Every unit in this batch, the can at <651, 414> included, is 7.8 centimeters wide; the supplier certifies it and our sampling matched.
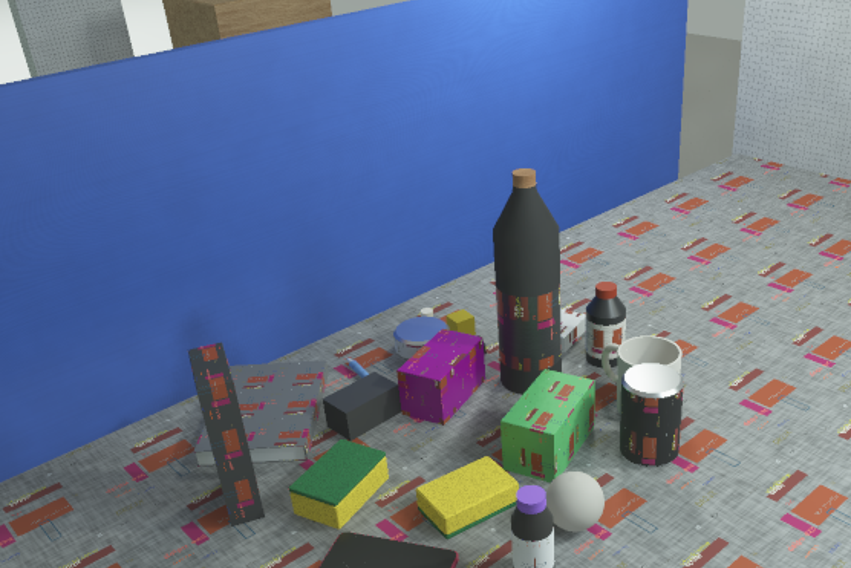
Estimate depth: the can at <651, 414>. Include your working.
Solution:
Real span = 7.8 cm (your figure)
Endpoints: (620, 413), (679, 416)
Apparent span = √((679 − 620)² + (416 − 413)²) = 59 px
Focal length ≈ 900 px
Distance = focal length × real span / apparent span = 900 × 7.8 / 59 = 119.0 cm
